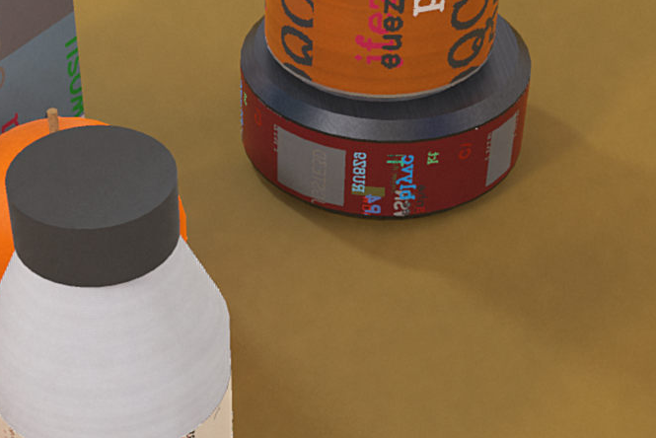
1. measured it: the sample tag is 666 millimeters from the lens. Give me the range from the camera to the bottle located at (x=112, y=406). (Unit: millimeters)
Around 267 millimeters.
